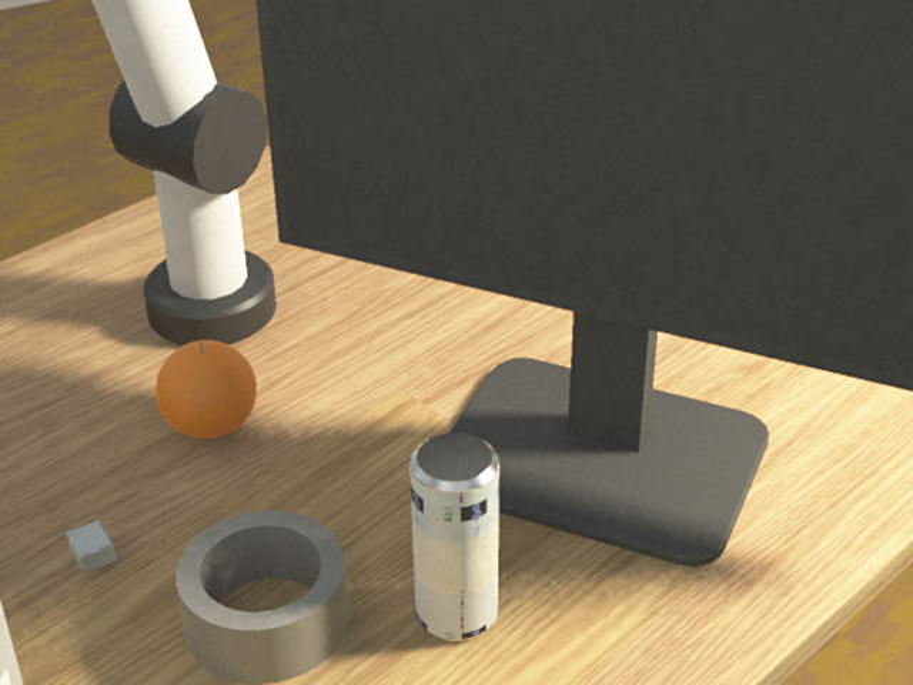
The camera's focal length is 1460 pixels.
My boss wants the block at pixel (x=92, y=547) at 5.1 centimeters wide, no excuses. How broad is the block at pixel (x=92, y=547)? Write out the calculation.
Depth ≈ 98.2 cm
Edge pixels: (73, 553), (109, 539)
Size in the image = √((109 − 73)² + (553 − 539)²) = 39 px
Real size = depth × size in the image / focal length = 98.2 × 39 / 1460 = 2.6 cm
